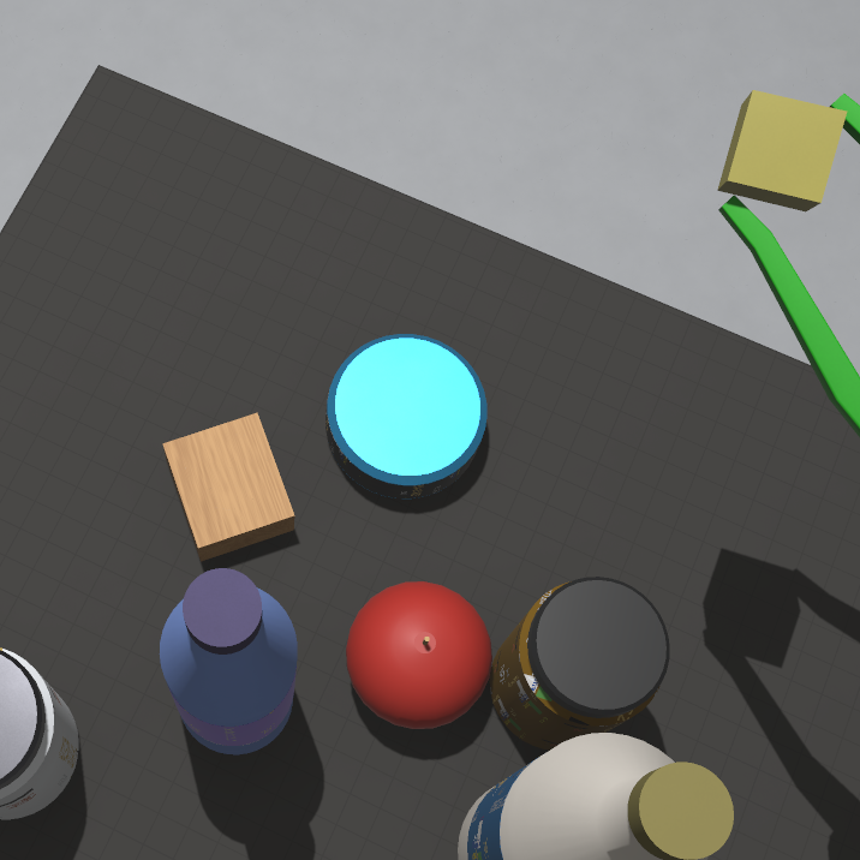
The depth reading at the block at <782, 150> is 50.9 centimeters.
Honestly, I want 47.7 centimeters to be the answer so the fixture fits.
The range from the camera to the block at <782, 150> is 50.9 centimeters.
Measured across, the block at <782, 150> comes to 3.3 centimeters.
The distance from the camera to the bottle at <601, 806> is 54.6 centimeters.
